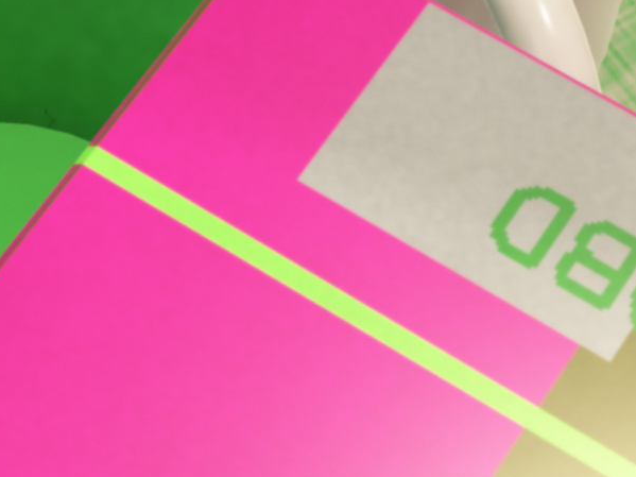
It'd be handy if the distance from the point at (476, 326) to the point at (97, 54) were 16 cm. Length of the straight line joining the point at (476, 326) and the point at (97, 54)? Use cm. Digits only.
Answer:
20.8
